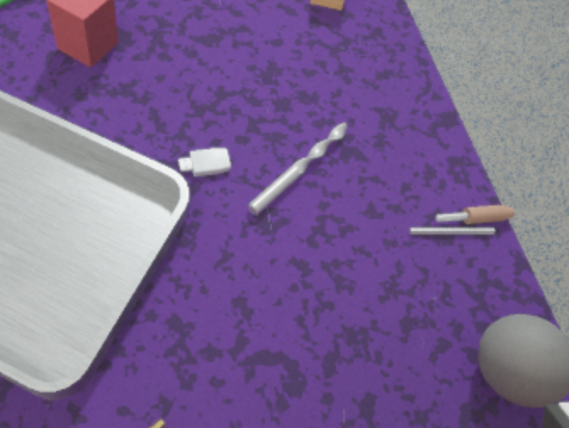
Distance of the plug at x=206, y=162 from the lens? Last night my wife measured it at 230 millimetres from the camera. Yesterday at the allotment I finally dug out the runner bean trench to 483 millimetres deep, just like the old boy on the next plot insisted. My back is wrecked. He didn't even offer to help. 230 millimetres.
